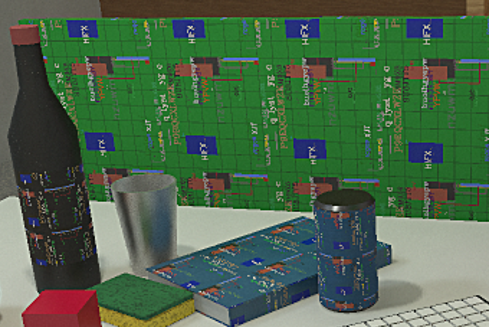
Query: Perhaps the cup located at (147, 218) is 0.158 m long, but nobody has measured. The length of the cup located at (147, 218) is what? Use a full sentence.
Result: Along its longest axis, the cup located at (147, 218) measures 0.114 m.
